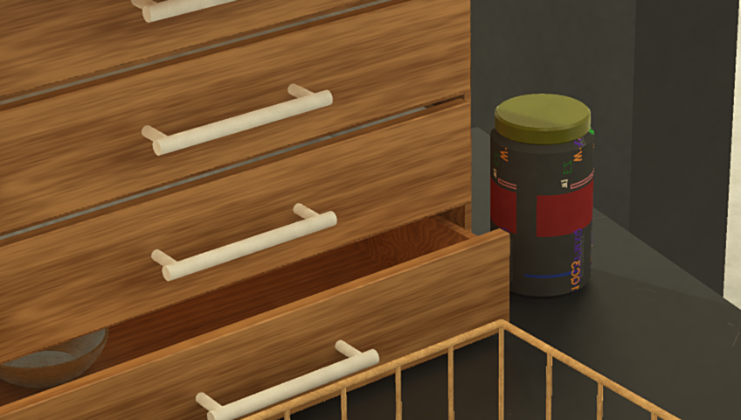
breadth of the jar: 8 centimetres.
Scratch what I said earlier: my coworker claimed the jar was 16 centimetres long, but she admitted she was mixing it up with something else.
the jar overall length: 17 centimetres.
